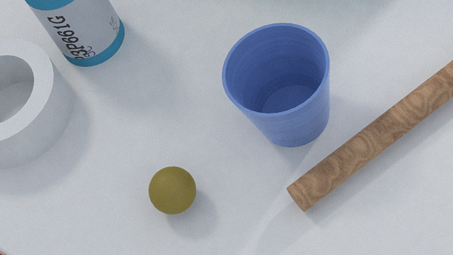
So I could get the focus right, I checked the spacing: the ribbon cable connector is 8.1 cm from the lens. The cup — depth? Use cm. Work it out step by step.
True size ≈ 8.8 cm
Endpoints: (223, 85), (329, 85)
Size in the image = 329 - 223 = 106 px
Focal length ≈ 1000 px
Distance = focal length * true size / size in the image = 1000 * 8.8 / 106 = 83.0 cm
